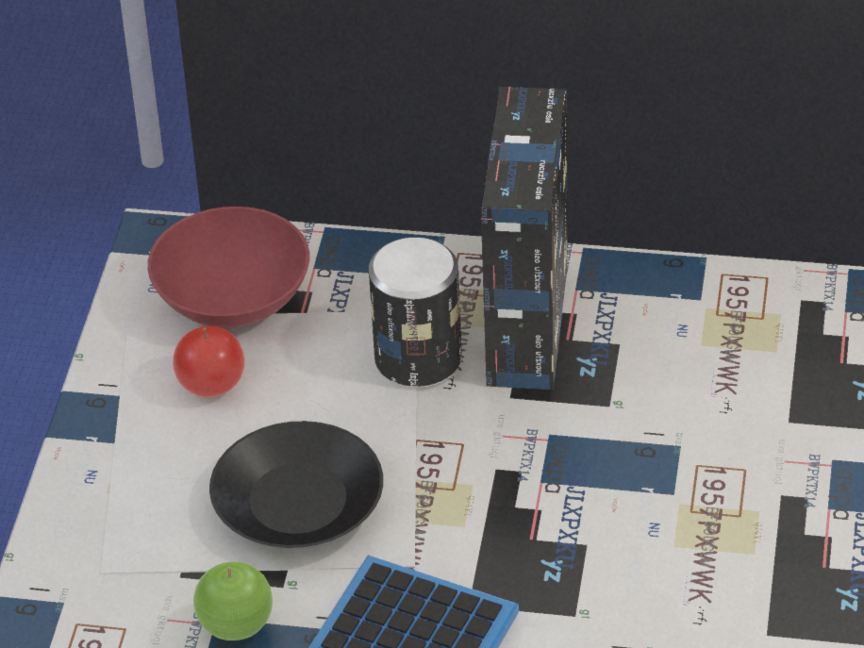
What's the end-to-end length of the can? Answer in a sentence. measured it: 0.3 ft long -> The longest visible dimension of the can is 0.3 ft.
